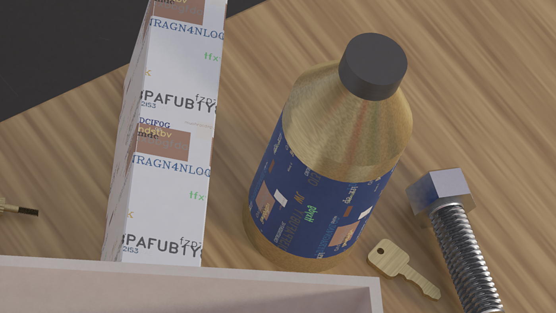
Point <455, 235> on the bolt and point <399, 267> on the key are 3 cm apart.
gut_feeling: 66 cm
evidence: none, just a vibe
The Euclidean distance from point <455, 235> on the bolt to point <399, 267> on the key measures 3 cm.
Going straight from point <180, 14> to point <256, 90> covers 11 cm.
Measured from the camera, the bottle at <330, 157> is 98 cm away.
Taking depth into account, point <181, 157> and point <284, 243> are 10 cm apart.
